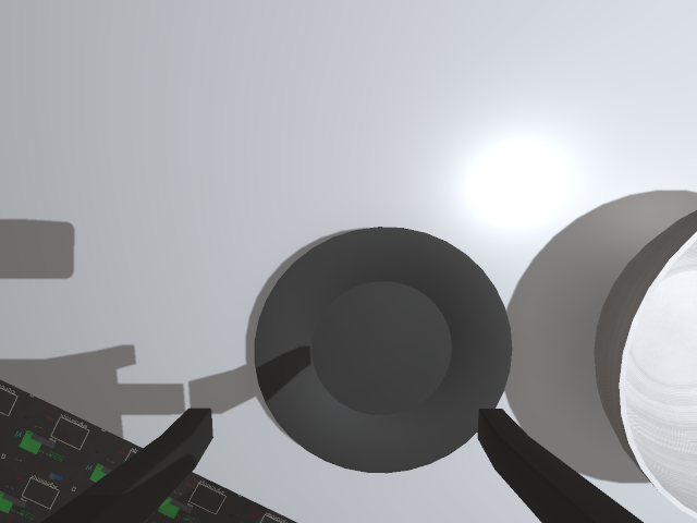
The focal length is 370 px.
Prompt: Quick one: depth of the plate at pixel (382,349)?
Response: Somewhere near 25.9 centimeters.

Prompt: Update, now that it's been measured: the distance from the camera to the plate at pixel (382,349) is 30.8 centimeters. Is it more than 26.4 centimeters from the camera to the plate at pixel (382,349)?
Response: yep

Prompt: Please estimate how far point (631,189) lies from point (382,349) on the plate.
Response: Straight line: 23.7 centimeters.

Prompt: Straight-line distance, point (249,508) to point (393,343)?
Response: Straight line: 155.1 centimeters.

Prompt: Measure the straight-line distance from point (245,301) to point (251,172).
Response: Straight line: 10.4 centimeters.

